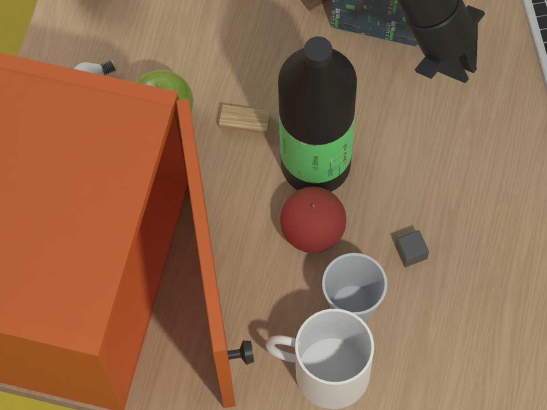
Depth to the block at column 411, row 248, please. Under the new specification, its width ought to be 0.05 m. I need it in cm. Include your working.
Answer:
Real span ≈ 3.5 cm
Opposite edges: (398, 254), (425, 243)
Span in pixels = √((425 - 398)² + (254 - 243)²) = 29 px
Focal length ≈ 1540 px
Depth = focal length × real span / span in pixels = 1540 × 3.5 / 29 = 185.9 cm
